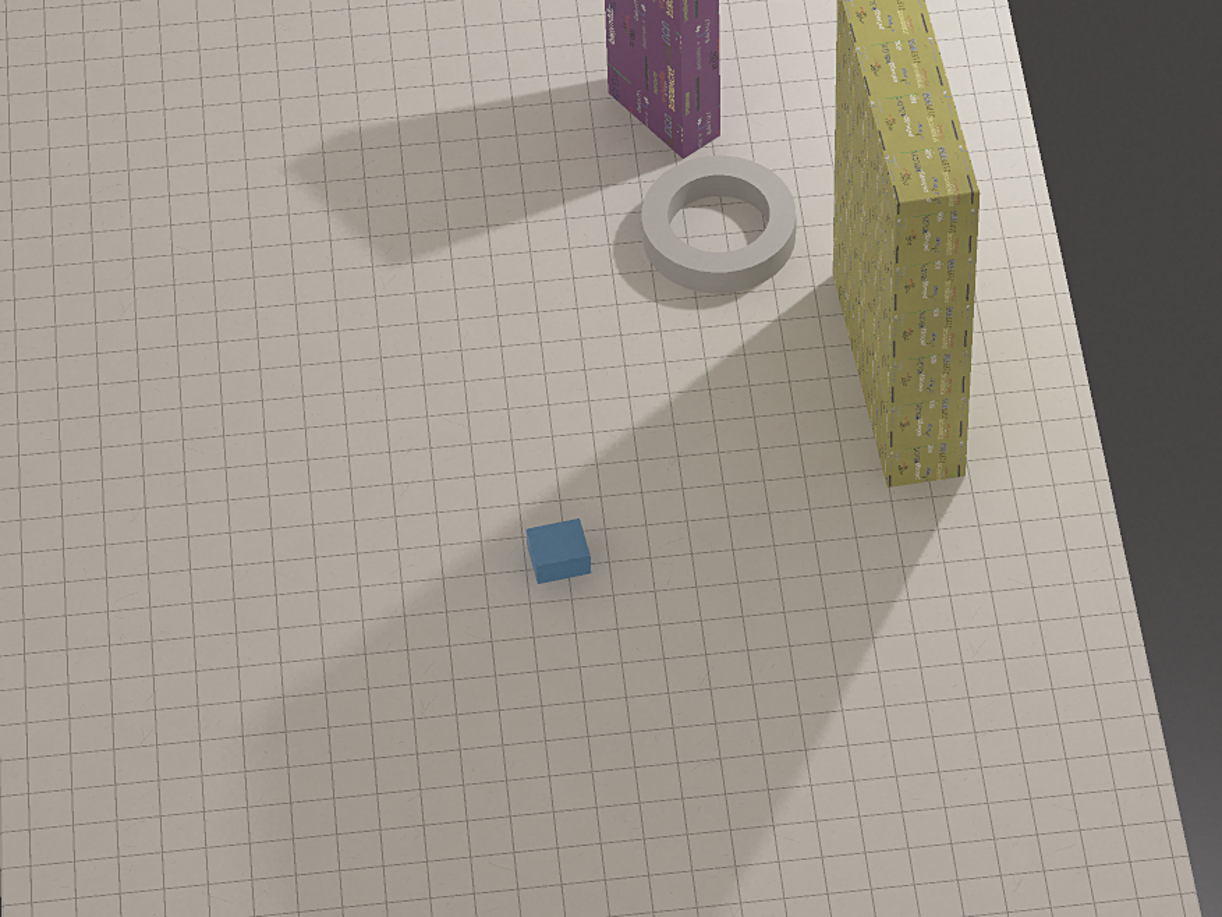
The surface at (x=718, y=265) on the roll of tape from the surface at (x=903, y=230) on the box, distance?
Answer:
about 0.34 meters
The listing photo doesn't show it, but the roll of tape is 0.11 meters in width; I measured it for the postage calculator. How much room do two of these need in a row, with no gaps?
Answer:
0.22 meters
